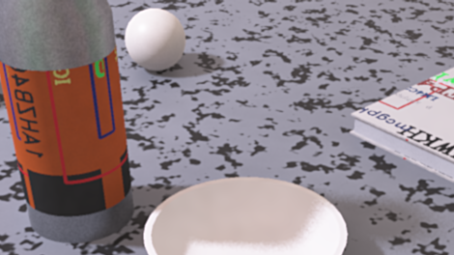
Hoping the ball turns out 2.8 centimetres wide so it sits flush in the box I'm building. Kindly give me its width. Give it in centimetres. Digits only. 3.9
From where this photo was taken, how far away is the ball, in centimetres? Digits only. 49.9
